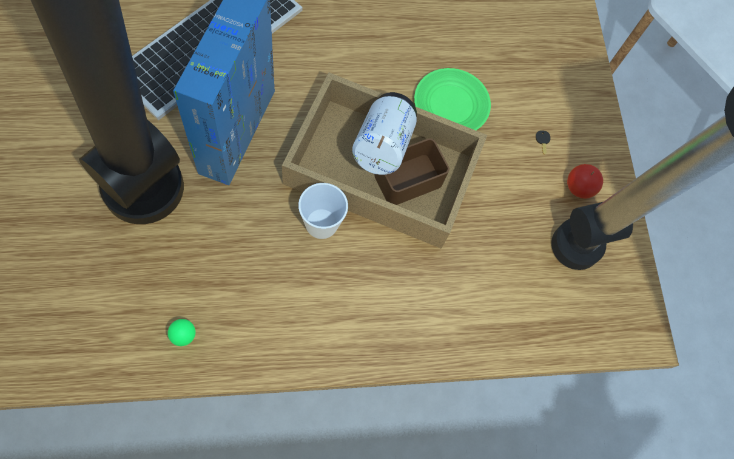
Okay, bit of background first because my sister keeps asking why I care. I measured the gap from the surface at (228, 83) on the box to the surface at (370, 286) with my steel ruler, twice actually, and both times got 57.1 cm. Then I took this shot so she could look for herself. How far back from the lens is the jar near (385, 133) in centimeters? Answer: 156.1 cm.
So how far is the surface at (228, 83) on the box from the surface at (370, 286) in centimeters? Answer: 57.1 cm.
